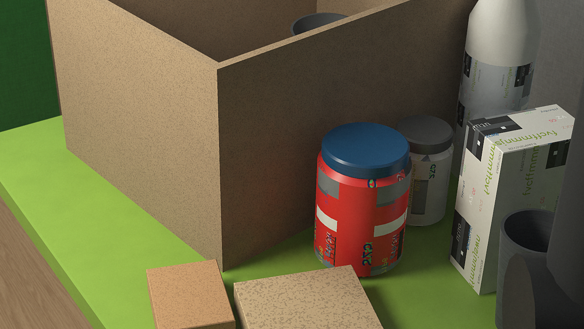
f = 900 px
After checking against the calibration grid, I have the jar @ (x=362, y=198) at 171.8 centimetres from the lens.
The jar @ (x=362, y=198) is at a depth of 171.8 centimetres.
